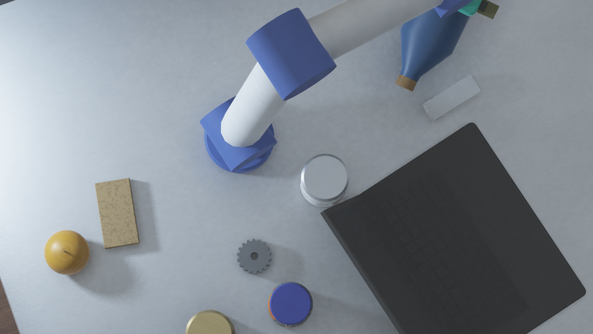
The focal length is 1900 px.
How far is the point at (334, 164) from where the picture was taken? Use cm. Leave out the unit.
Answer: 290
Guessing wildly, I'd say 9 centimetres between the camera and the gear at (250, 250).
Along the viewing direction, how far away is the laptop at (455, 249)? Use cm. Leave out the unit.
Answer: 299
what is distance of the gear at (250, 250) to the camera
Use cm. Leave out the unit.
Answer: 297
